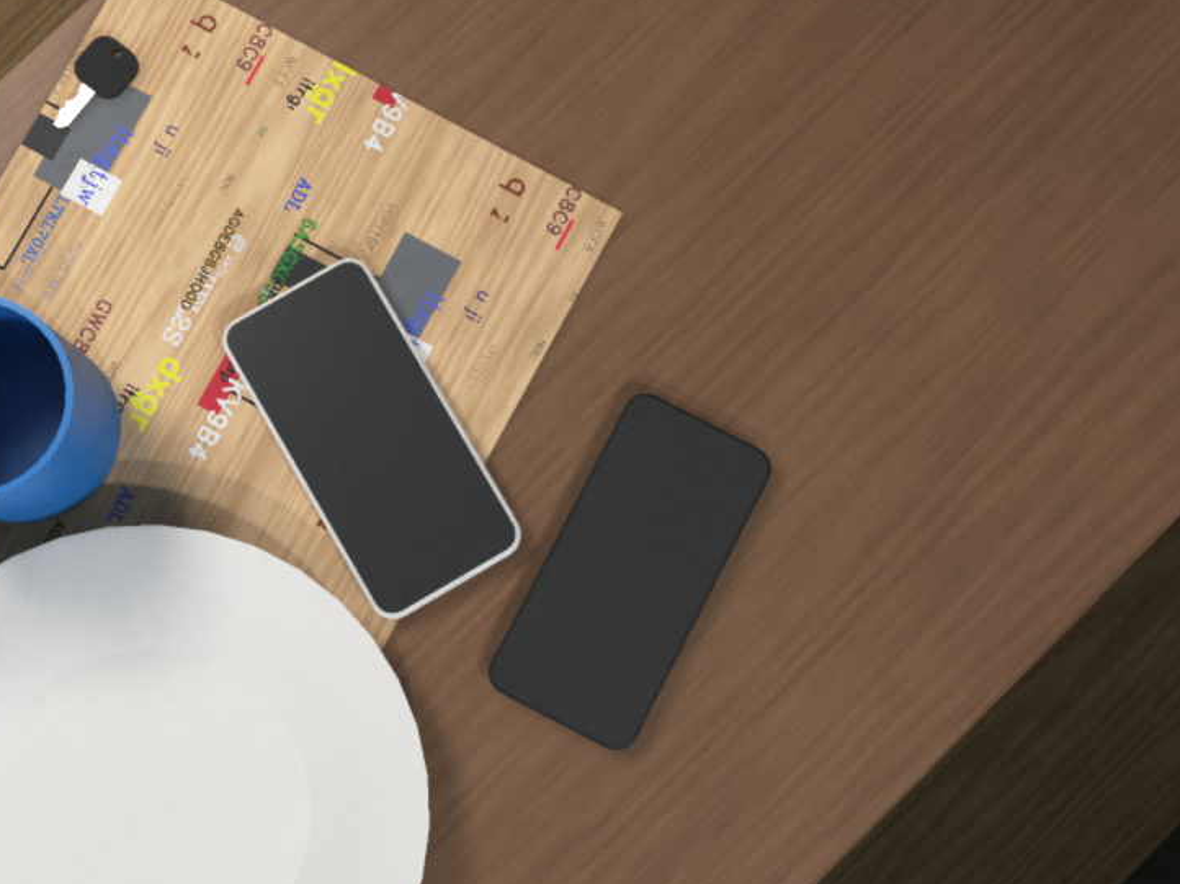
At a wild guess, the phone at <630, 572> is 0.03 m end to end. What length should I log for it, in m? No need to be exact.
0.15 m
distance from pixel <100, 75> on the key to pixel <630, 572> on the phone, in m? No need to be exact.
0.33 m
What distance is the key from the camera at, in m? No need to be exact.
1.04 m
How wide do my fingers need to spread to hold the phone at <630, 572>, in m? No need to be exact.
0.07 m
